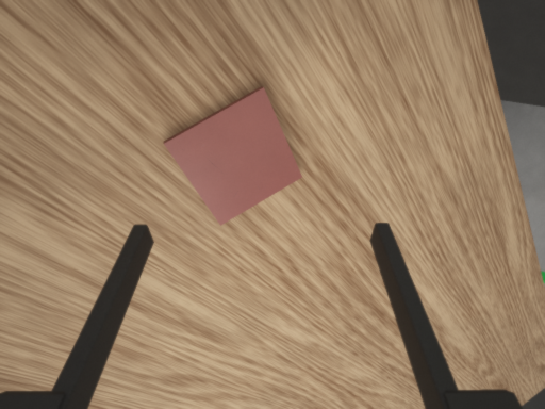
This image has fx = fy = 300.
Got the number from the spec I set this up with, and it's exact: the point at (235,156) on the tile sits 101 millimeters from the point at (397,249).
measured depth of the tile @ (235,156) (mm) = 155
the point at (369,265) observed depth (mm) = 237
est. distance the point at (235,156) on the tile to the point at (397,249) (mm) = 101
